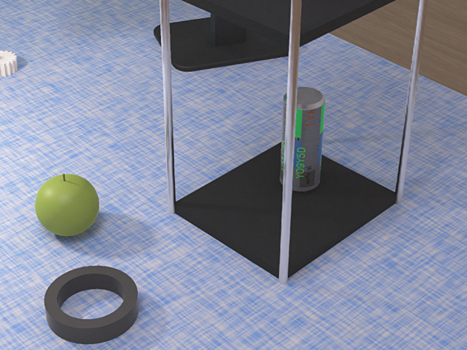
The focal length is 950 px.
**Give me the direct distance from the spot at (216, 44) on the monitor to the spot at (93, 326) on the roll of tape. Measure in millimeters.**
698 millimeters.

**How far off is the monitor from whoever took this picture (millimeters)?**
1592 millimeters.

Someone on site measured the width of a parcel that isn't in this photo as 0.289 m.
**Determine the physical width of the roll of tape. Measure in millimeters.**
102 millimeters.

